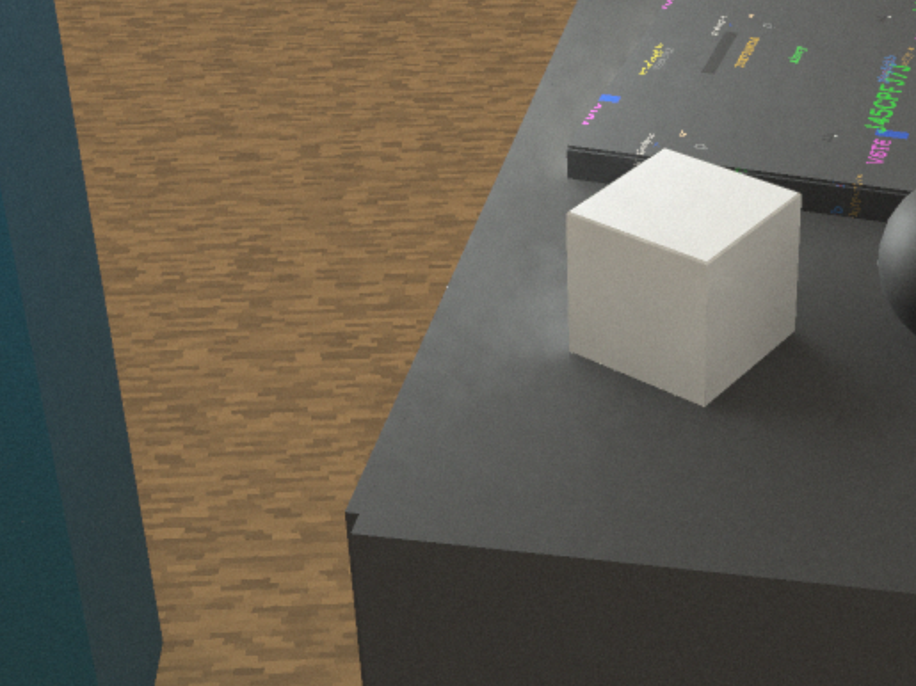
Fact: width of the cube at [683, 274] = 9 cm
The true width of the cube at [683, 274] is 9 cm.
